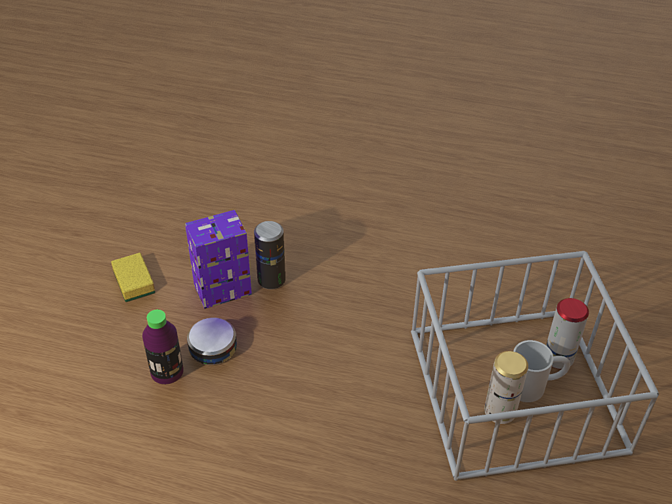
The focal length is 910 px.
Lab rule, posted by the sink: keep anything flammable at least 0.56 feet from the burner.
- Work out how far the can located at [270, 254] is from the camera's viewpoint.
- The scene depth at the can located at [270, 254] is 5.4 feet.
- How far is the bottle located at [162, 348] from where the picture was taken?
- The distance between the lens and the bottle located at [162, 348] is 4.9 feet.
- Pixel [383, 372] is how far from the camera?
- Pixel [383, 372] sits 5.1 feet from the camera.
